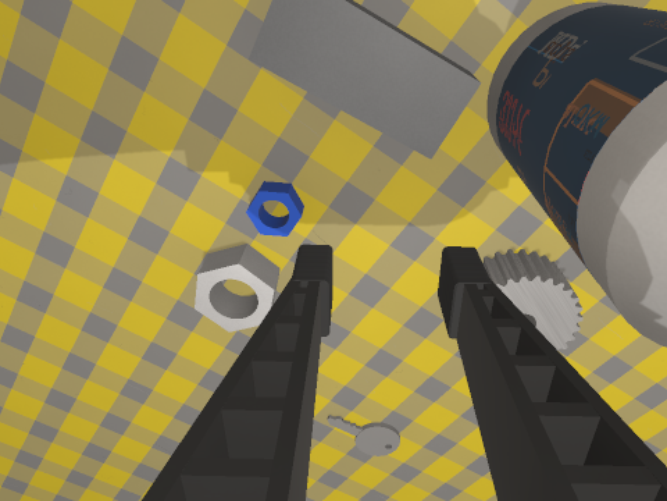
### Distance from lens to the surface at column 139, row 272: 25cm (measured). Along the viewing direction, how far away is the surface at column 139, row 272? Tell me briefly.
According to the information above, 25cm.

